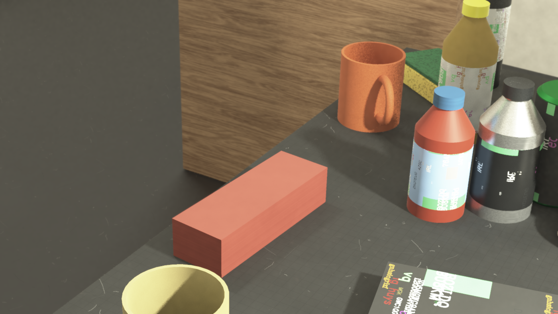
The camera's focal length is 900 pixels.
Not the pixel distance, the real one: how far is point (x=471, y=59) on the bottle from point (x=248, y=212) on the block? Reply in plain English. Around 343 mm.
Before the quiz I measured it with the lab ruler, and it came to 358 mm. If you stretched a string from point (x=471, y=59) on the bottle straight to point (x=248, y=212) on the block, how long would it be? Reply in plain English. It's 358 mm, as stated.
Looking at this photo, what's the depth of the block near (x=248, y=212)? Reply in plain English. It's 888 mm away.
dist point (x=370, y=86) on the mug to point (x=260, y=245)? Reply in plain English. It comes to 305 mm.
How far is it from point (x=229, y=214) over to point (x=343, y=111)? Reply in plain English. 323 mm
